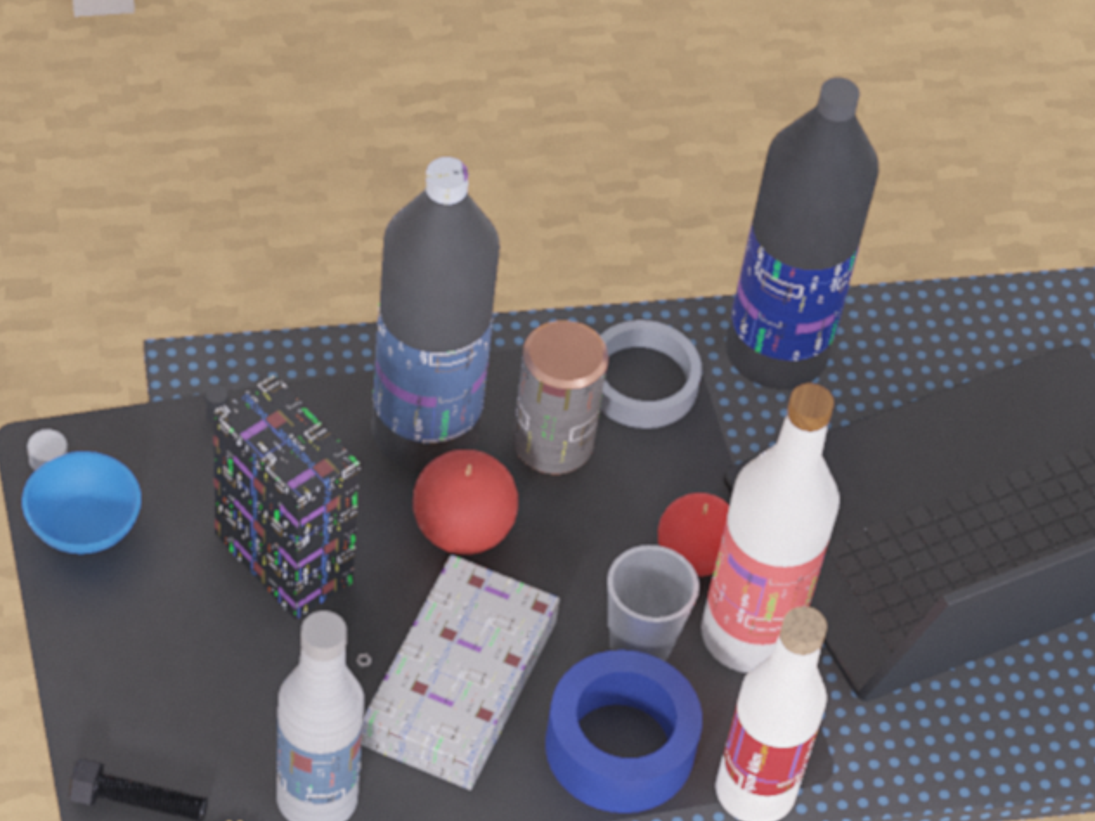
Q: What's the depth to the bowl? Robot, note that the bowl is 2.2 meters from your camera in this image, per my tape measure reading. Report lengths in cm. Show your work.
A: Depth ≈ 220.0 cm (as stated)
So the depth is 220.0 cm.
